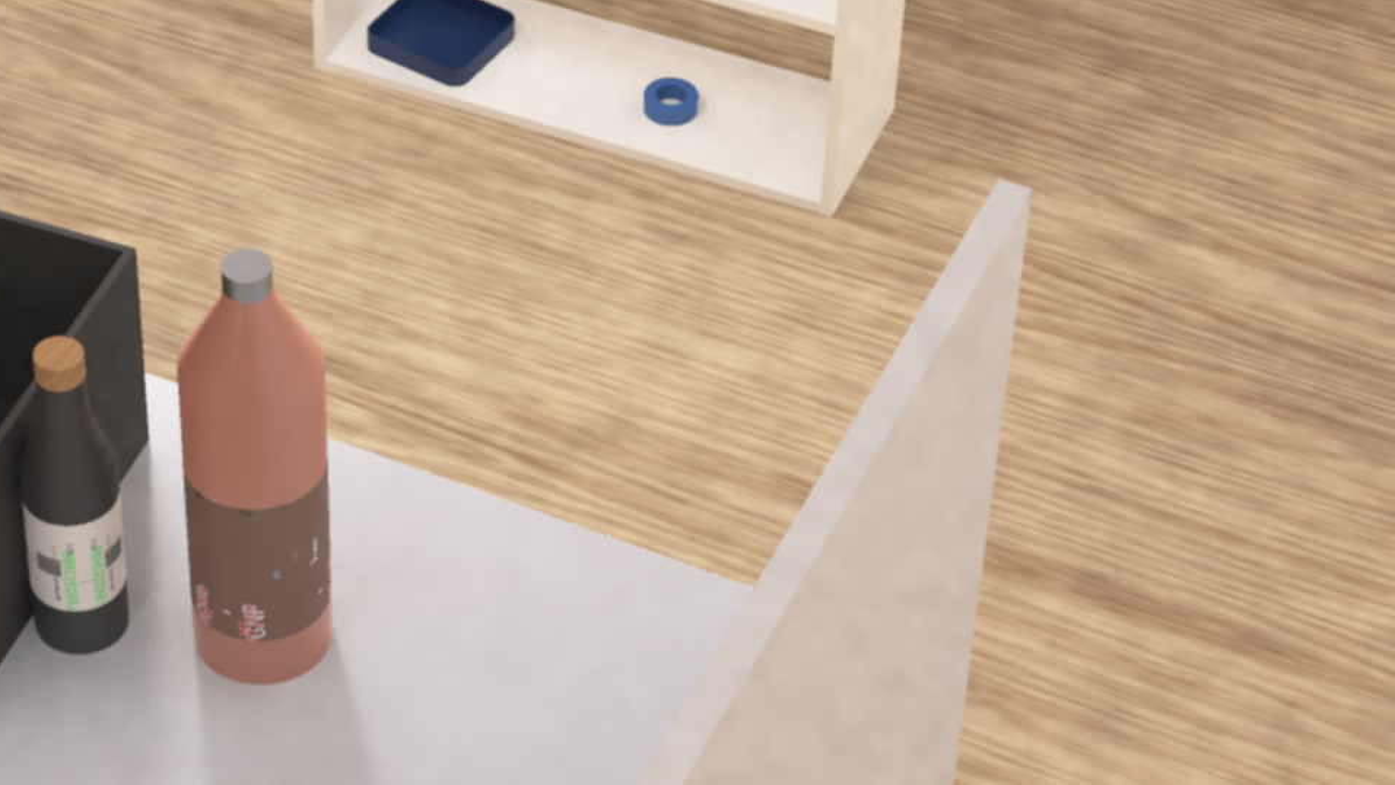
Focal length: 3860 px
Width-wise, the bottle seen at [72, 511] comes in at 0.2 ft.
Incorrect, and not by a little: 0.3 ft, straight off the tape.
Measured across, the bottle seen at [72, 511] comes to 0.3 ft.
